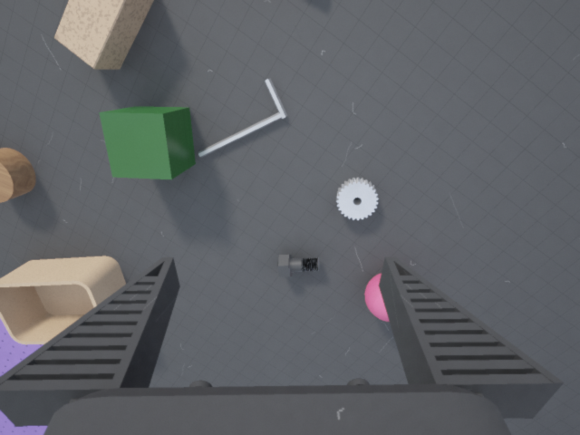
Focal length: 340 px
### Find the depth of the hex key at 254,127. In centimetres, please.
25.7 cm

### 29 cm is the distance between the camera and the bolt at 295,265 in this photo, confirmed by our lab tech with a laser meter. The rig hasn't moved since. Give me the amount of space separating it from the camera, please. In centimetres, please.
29 cm

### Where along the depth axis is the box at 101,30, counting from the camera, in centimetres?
22 cm

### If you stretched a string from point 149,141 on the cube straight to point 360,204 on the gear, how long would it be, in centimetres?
15.9 cm

